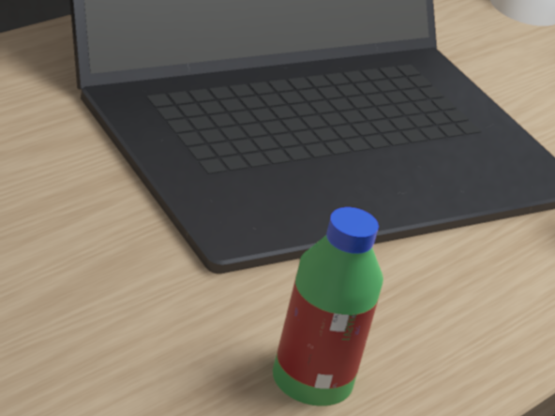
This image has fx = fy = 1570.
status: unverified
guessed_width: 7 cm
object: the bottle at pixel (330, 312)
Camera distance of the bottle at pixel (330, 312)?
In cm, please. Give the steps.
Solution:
Actual span ≈ 5.3 cm
Opposite edges: (291, 295), (372, 317)
Span in pixels = sqrt((372 - 291)^2 + (317 - 295)^2) = 84 px
Depth = focal length * actual span / span in pixels = 1570 * 5.3 / 84 = 99.1 cm
